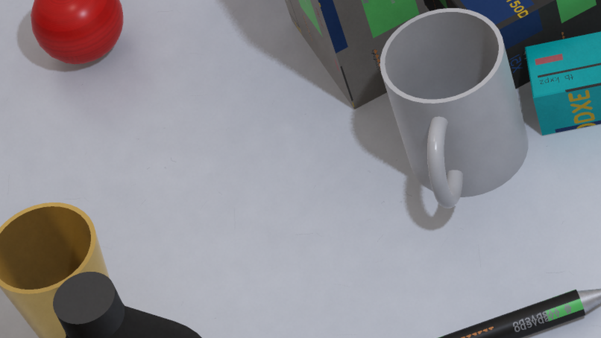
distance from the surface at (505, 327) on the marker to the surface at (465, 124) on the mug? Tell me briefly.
Somewhere around 0.13 metres.
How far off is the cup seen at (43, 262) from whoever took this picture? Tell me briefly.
Depth: 1.54 metres.
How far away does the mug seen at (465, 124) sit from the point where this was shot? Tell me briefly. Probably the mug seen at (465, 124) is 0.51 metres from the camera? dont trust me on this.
Approximately 1.51 metres.
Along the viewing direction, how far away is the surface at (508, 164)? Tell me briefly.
About 1.55 metres.
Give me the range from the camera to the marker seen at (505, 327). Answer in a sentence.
I'd estimate 1.47 metres.
